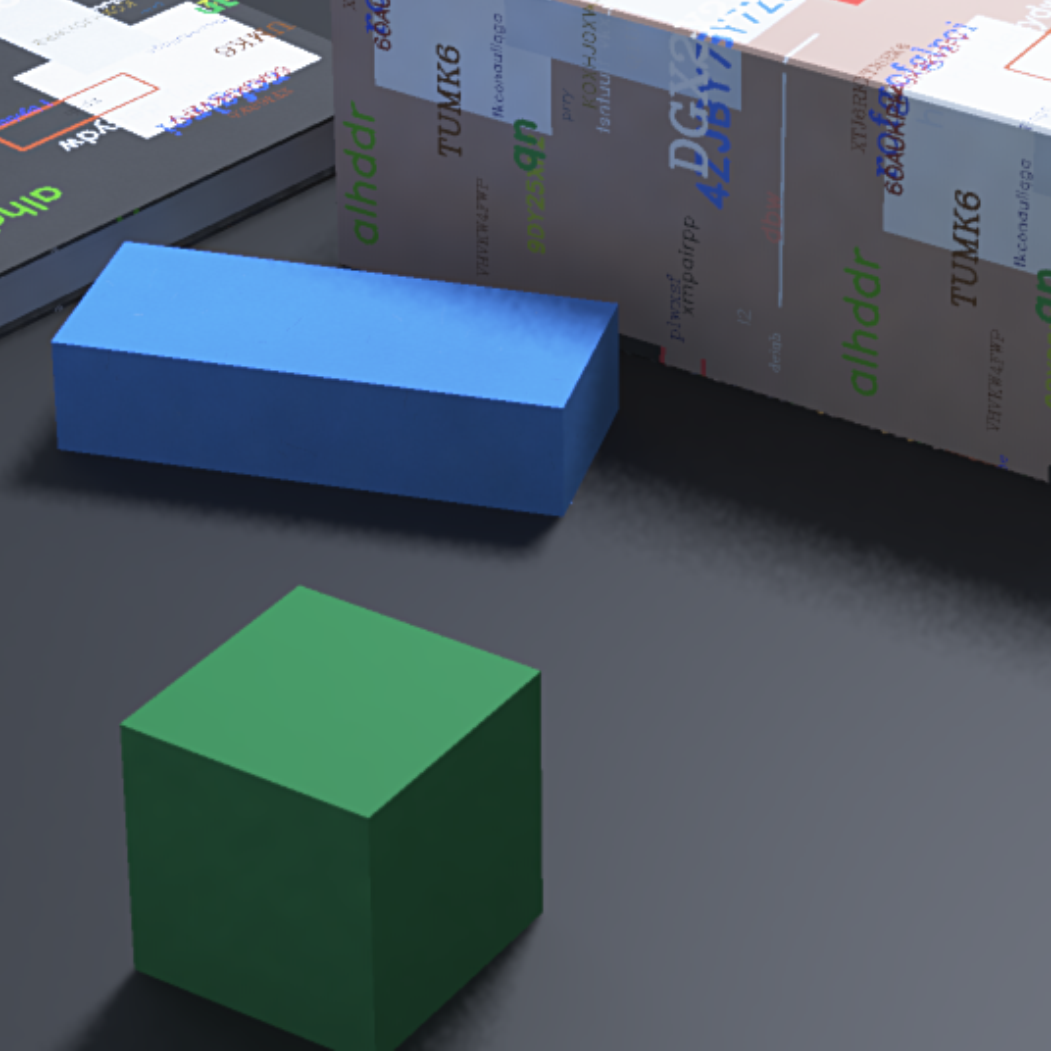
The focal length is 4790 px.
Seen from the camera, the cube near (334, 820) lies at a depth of 25.5in.
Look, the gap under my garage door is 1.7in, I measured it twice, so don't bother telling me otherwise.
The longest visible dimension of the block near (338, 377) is 3.7in.
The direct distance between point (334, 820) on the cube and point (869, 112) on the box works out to 7.4in.
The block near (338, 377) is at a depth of 31.1in.
